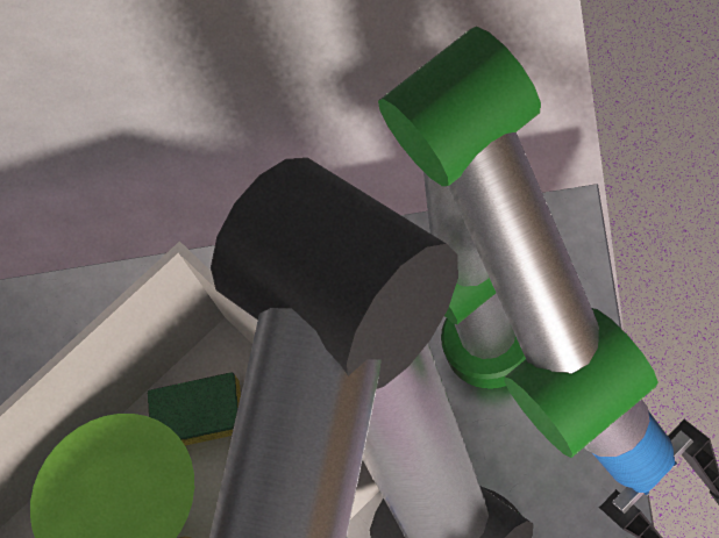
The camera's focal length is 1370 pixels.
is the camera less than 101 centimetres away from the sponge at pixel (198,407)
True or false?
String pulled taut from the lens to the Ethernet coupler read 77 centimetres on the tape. False.
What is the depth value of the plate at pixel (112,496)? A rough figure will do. 147 centimetres.
